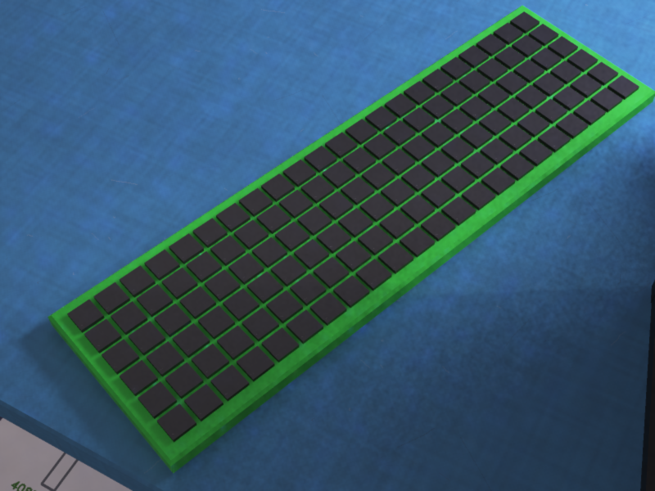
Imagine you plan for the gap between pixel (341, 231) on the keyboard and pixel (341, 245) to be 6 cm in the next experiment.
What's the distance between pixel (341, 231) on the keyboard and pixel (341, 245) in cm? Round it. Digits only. 1
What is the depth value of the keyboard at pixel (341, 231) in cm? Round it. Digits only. 61
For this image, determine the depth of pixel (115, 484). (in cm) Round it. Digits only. 129
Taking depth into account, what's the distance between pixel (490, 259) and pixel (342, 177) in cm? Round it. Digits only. 11
